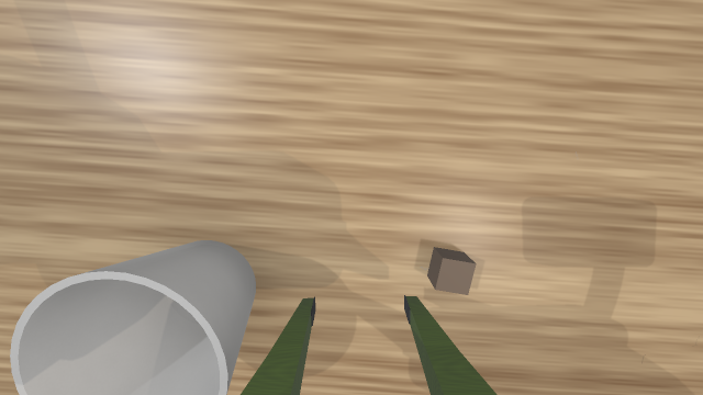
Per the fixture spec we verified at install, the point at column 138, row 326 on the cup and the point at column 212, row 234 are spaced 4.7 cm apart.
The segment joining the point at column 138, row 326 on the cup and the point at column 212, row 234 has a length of 4.7 cm.
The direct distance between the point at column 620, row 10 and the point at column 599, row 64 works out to 2.2 cm.
